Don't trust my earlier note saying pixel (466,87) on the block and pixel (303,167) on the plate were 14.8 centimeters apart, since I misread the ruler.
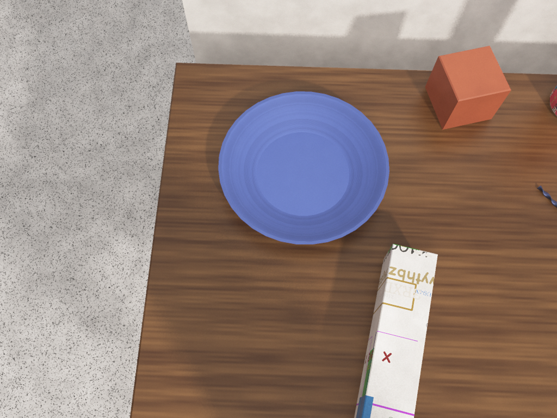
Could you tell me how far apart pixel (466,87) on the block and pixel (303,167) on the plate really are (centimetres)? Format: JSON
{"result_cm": 17.2}
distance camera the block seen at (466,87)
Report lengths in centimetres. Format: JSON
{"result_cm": 51.4}
